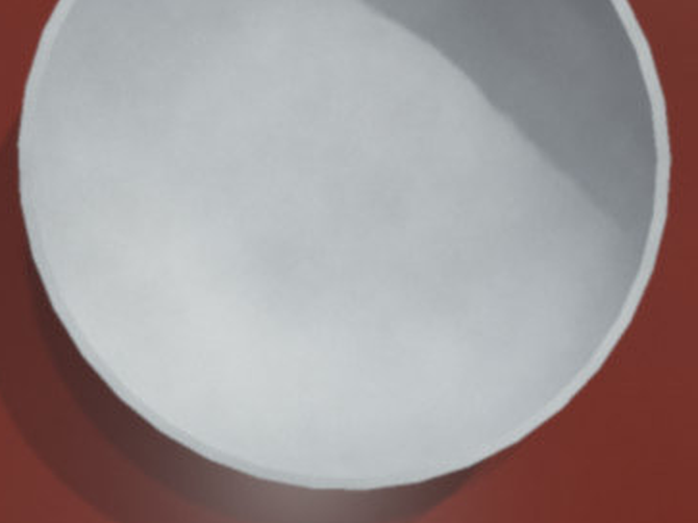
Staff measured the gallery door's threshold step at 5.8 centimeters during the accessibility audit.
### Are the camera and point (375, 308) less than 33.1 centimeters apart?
Yes.

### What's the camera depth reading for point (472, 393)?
25.6 centimeters from the camera.

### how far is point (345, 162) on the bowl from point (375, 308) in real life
Somewhere around 4.1 centimeters.

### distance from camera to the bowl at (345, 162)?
26.5 centimeters or so.

